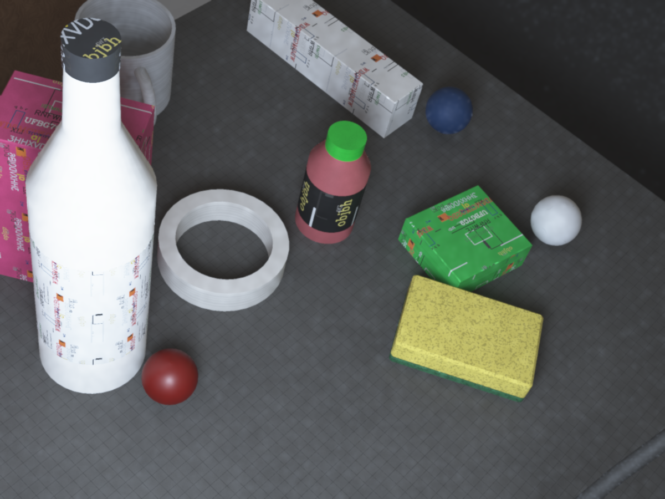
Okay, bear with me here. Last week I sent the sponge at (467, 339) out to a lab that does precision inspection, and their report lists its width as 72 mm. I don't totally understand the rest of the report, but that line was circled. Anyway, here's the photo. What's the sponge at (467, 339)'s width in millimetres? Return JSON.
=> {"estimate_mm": 72}
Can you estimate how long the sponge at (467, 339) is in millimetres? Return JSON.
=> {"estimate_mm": 108}
